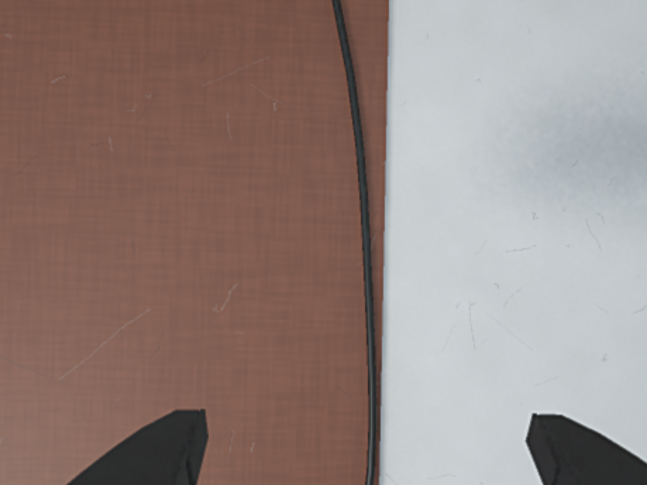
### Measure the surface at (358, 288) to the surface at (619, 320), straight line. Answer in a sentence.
Measured in 3D, the distance from the surface at (358, 288) to the surface at (619, 320) is 5.2 inches.

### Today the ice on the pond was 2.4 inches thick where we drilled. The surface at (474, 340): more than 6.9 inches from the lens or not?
Yes.

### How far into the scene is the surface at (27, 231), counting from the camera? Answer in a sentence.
Along the camera's viewing axis, the surface at (27, 231) is 10.2 inches out.

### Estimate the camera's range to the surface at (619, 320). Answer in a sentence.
The distance from the camera to the surface at (619, 320) is 10.9 inches.

